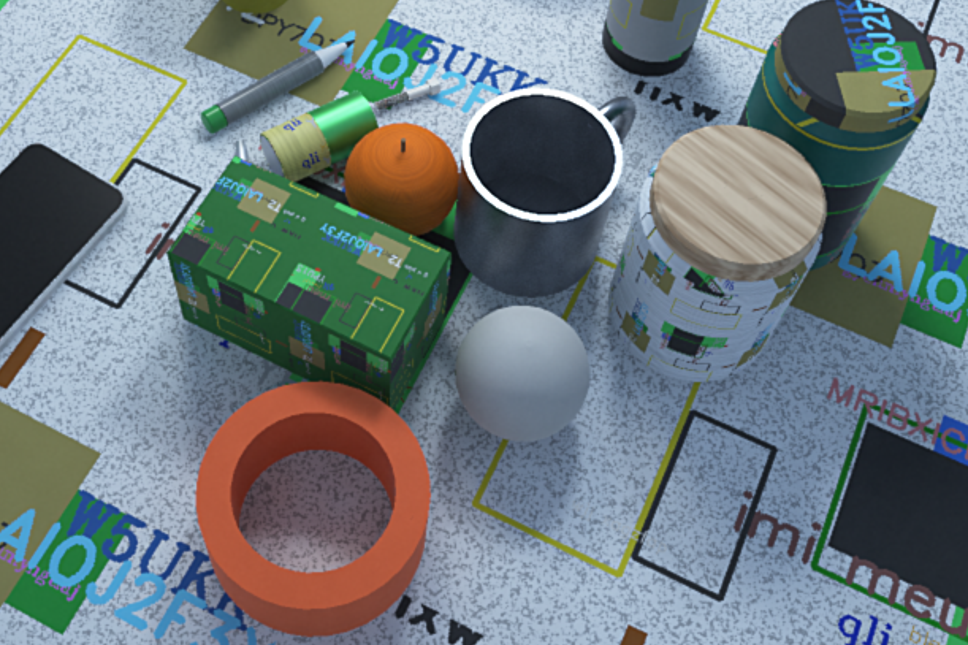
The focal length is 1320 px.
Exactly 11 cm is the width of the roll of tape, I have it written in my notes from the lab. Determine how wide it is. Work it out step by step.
True size = 11.0 cm (from the question)
Answer: 11.0 cm
